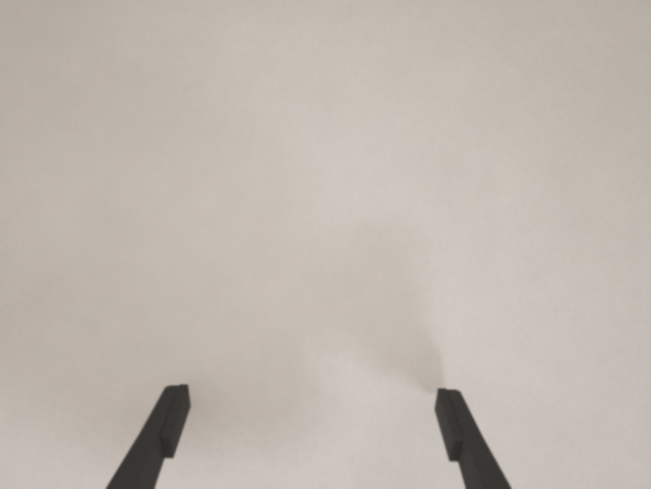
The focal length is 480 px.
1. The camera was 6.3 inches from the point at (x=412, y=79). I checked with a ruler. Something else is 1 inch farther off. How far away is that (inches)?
7.3
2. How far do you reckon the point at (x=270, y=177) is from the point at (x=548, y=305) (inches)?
3.8
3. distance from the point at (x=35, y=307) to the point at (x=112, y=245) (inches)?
1.1
